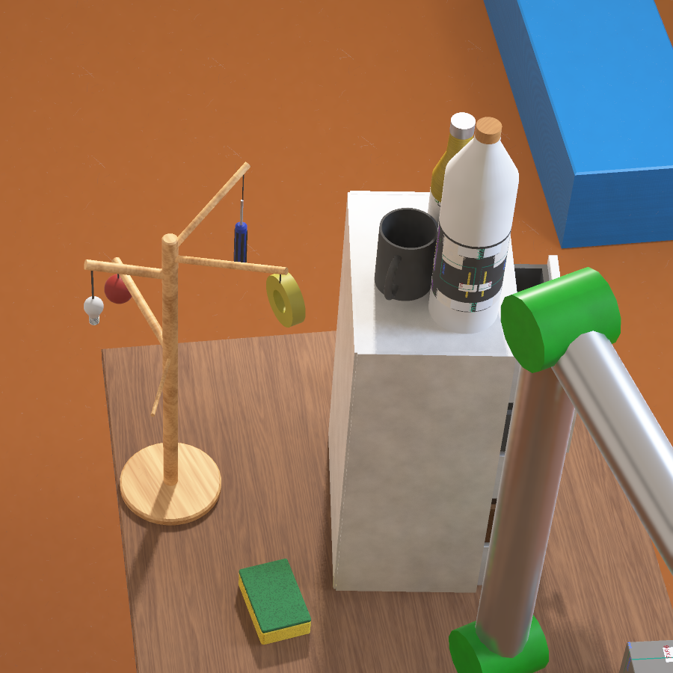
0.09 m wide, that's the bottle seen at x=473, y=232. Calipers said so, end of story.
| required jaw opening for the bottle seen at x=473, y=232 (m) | 0.09 |
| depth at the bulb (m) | 3.04 |
